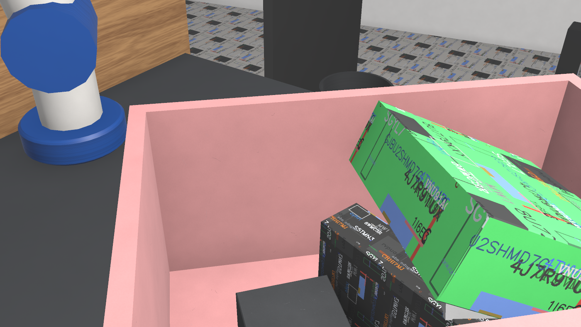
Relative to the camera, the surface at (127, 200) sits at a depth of 34.1 cm.
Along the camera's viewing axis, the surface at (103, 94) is 83.2 cm out.
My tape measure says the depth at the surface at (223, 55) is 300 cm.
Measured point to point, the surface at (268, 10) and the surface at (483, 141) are 166.5 cm apart.
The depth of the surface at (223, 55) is 300 cm.
